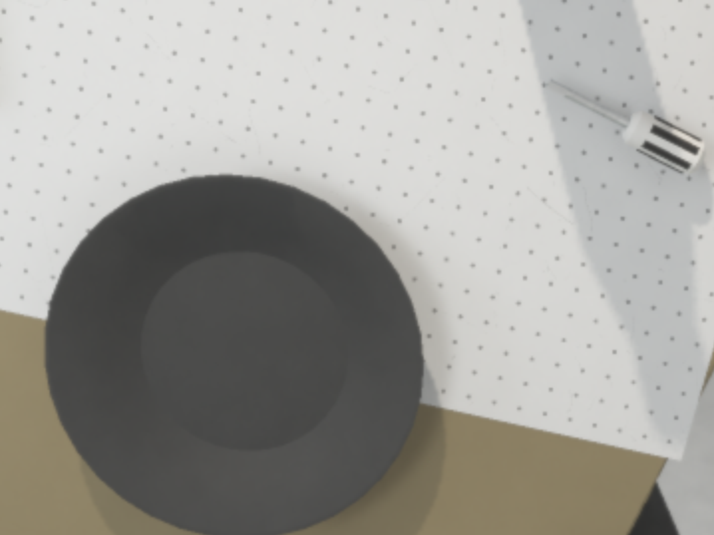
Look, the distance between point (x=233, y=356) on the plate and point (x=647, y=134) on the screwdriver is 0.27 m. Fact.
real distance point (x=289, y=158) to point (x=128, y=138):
0.09 m
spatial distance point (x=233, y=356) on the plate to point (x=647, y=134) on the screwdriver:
0.27 m
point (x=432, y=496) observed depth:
0.611 m
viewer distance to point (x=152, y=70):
0.589 m
